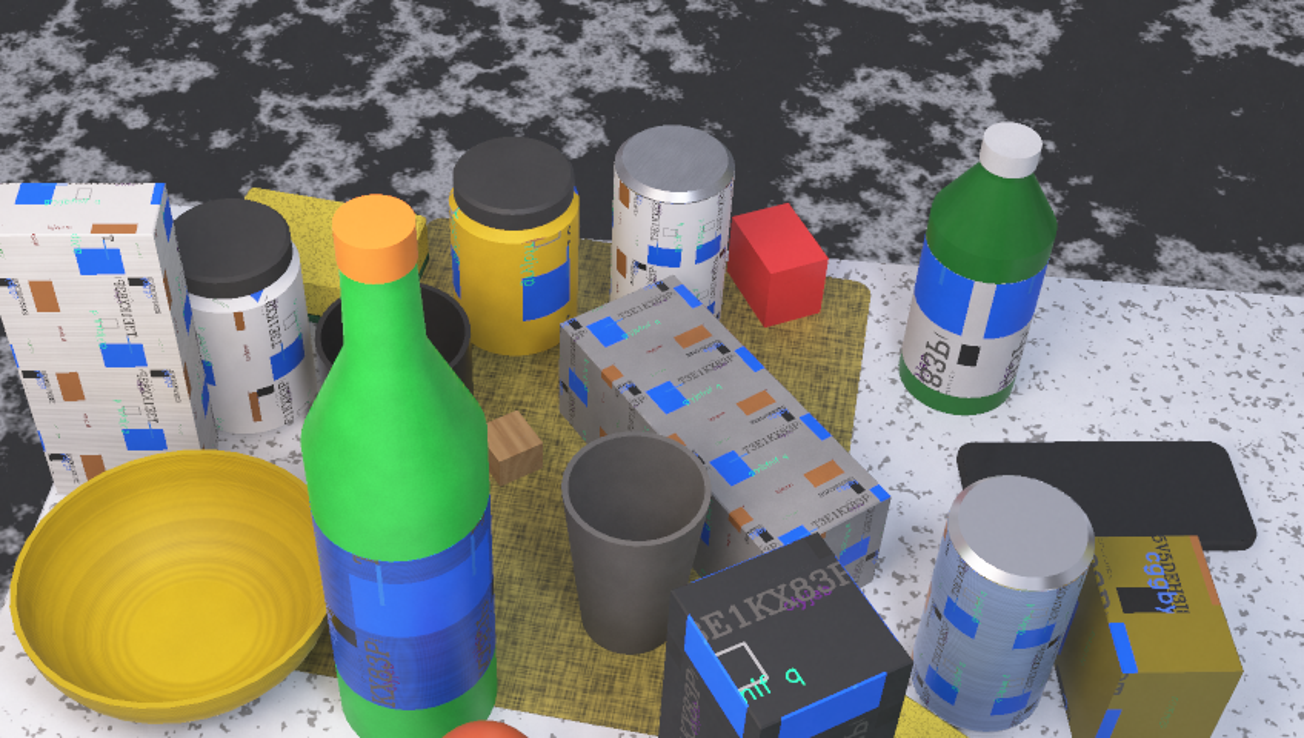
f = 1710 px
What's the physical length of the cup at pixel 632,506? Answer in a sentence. I make the cup at pixel 632,506 about 11 centimeters.
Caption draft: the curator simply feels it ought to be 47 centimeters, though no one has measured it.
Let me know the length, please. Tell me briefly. Somewhere around 11 centimeters.
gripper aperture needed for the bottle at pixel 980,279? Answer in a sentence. My estimate is 6.6 centimeters.
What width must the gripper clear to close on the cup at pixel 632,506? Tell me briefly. Just about 6.2 centimeters.
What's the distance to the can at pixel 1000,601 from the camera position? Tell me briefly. 75.6 centimeters or so.
